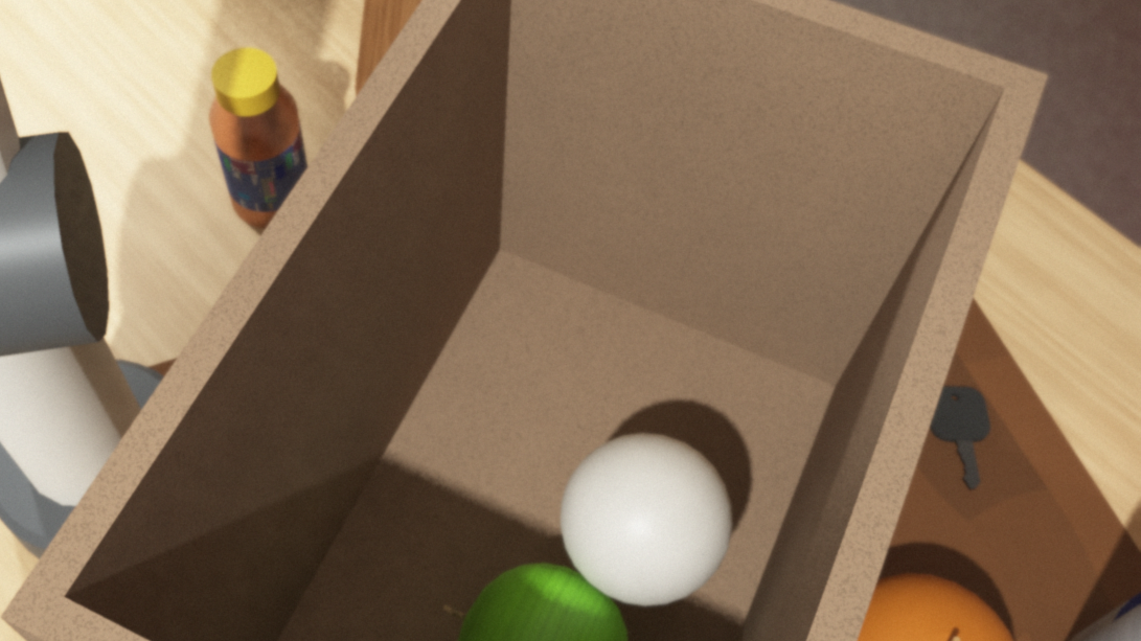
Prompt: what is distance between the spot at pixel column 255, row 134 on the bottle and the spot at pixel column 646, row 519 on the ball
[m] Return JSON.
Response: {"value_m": 0.262}

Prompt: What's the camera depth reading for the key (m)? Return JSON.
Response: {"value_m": 0.591}

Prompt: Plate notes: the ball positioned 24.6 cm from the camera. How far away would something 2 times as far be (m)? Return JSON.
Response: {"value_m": 0.492}

